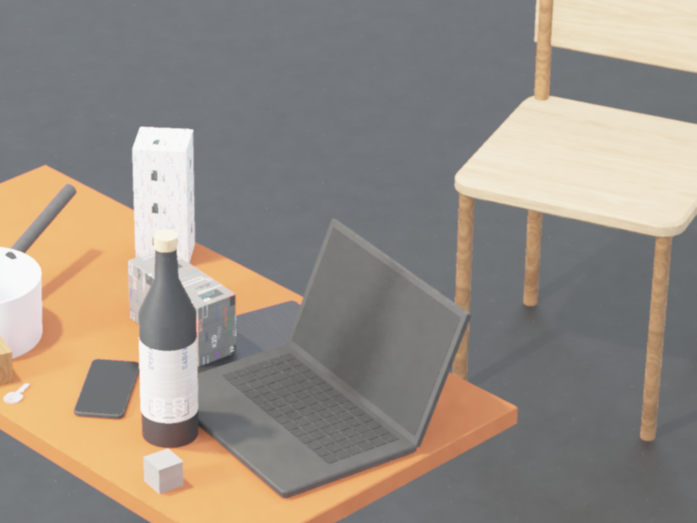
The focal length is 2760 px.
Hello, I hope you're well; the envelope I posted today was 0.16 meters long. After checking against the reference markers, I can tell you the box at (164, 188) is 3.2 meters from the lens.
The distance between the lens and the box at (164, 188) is 3.2 meters.
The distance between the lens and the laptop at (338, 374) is 3 meters.
